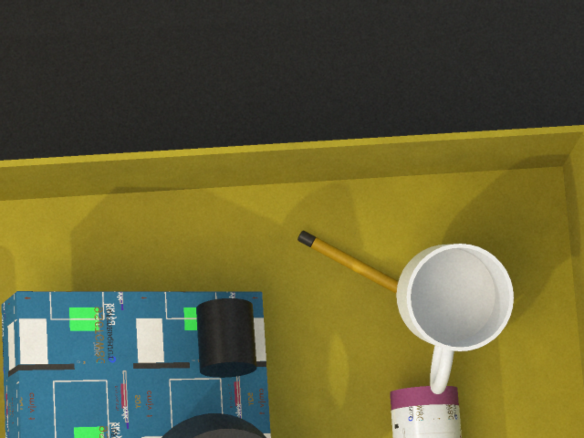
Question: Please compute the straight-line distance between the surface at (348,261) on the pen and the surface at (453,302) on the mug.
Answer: Approx. 0.1 m

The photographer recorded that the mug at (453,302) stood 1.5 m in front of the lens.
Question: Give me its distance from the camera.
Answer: 1.5 m

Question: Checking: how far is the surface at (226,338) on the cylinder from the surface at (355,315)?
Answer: Approx. 0.15 m

